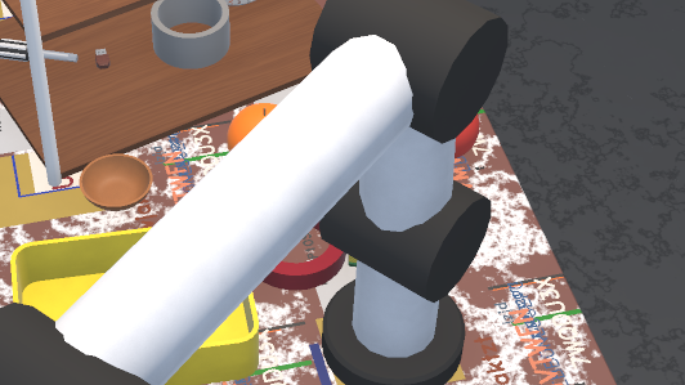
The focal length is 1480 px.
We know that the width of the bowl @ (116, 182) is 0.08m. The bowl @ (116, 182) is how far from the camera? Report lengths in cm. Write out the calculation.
Physical span ≈ 8.0 cm (your figure)
Edges: (80, 182), (151, 182)
Span in the image = 151 − 80 = 71 px
Distance = focal length × physical span / span in the image = 1480 × 8.0 / 71 = 166.8 cm
